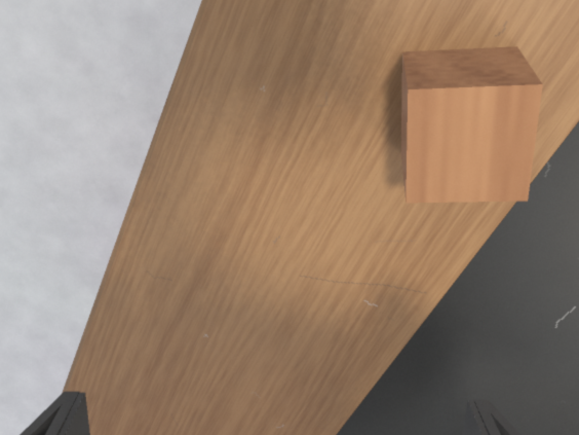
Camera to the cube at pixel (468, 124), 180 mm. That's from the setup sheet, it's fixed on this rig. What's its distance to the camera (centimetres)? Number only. 18
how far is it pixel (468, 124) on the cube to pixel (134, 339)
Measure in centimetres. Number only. 17.4
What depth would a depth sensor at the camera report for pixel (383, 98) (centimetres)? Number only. 21.5
